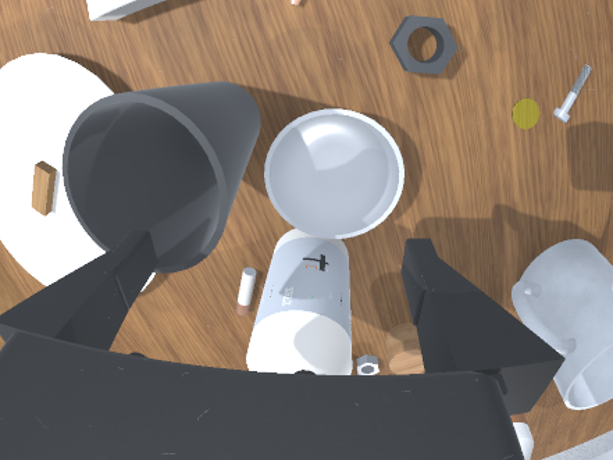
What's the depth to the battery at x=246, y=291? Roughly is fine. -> 27 cm or so.
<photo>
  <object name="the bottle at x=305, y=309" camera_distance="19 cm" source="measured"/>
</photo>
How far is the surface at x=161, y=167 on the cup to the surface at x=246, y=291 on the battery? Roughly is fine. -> 13 cm
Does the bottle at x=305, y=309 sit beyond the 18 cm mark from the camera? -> yes
